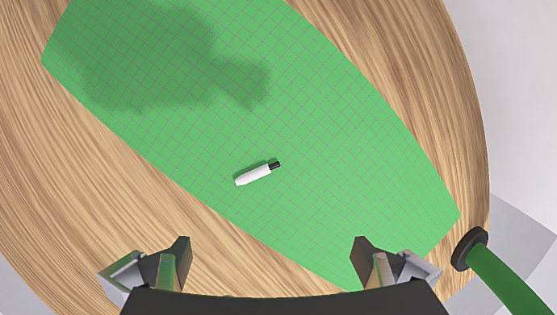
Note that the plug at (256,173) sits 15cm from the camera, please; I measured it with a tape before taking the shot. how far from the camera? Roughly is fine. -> 15cm
